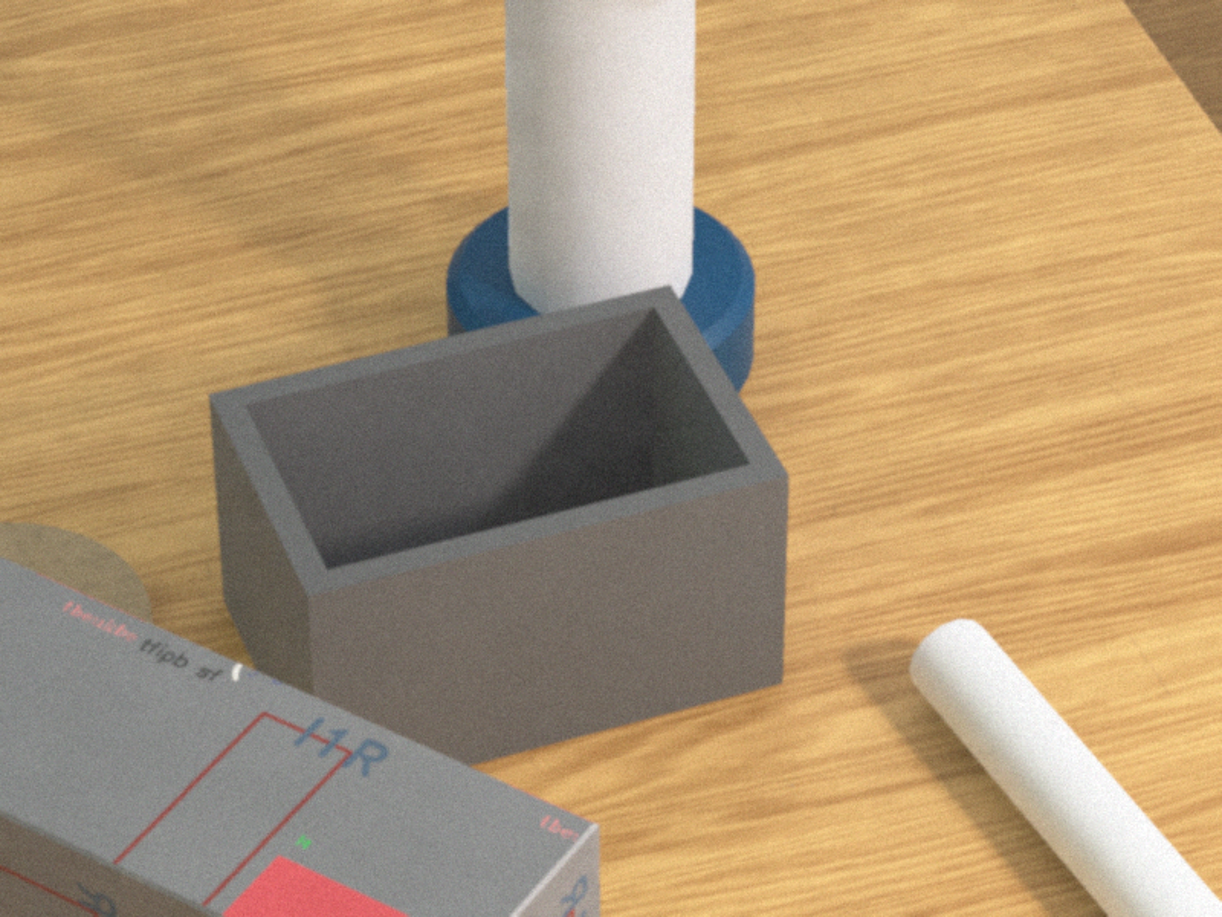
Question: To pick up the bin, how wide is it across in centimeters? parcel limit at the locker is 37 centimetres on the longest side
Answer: 12 centimetres

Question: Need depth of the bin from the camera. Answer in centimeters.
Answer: 130 centimetres

